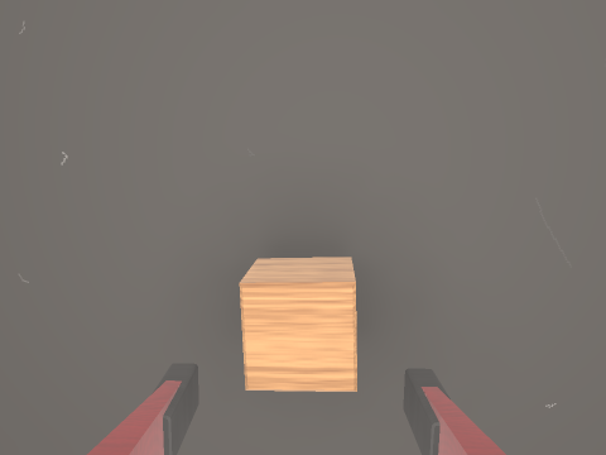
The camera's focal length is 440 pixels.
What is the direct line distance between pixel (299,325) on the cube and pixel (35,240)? around 10.4 cm
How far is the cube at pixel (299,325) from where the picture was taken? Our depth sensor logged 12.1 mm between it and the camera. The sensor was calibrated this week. 12.1 mm can't be right. It looks like about 12.1 cm.
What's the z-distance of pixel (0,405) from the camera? around 16.8 cm
